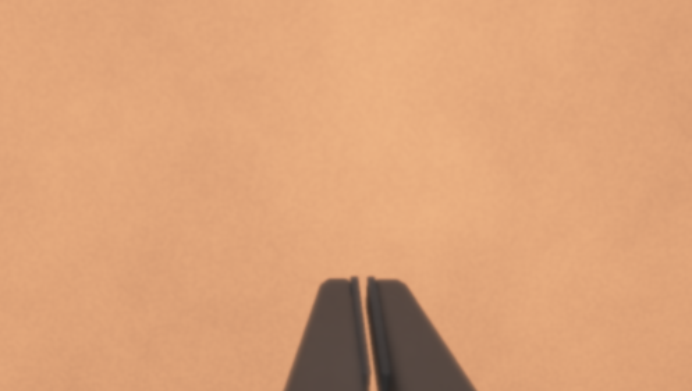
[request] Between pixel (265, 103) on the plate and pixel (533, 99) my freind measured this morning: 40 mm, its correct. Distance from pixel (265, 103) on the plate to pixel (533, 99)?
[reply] It comes to 40 mm.
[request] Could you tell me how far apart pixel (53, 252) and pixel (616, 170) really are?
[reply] 87 mm
